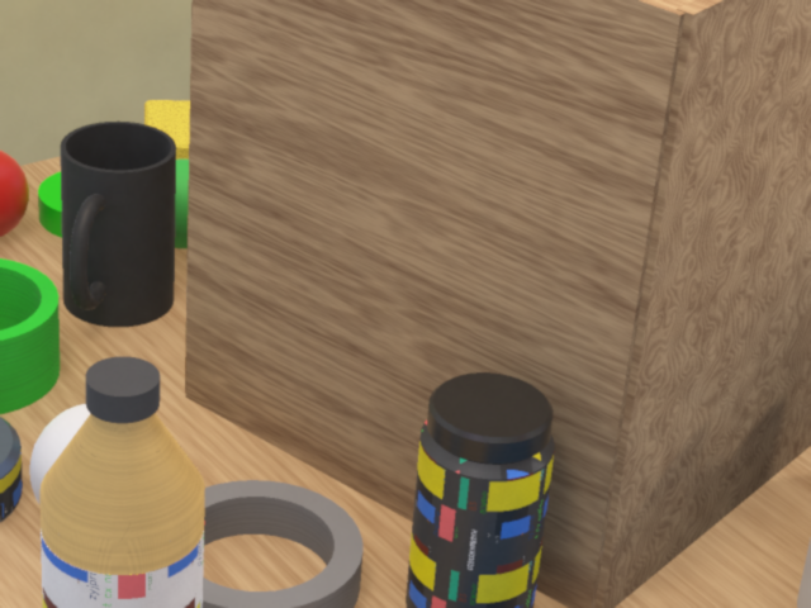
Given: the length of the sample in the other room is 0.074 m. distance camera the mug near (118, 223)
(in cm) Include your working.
Real span ≈ 12.2 cm
Endpoints: (117, 122), (117, 327)
Span in the image = 327 - 122 = 205 px
Focal length ≈ 2010 px
Depth = focal length * real span / span in the image = 2010 * 12.2 / 205 = 119.6 cm
